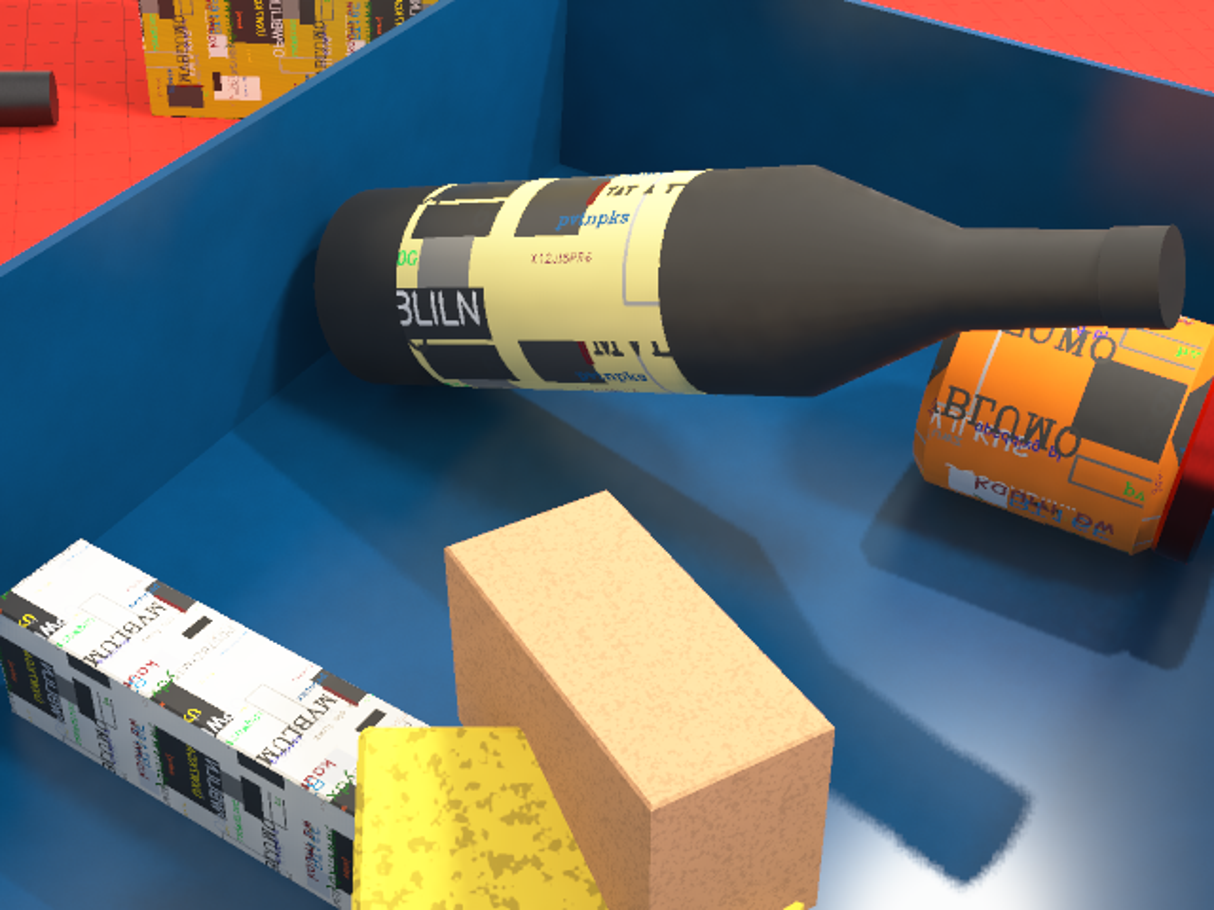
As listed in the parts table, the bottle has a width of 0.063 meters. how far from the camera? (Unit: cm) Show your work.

Real size ≈ 6.3 cm (from the question)
Edge pixels: (750, 169), (750, 395)
Size in pixels = 395 - 169 = 226 px
Focal length ≈ 1620 px
Distance from the camera = focal length × real size / size in pixels = 1620 × 6.3 / 226 = 45.2 cm
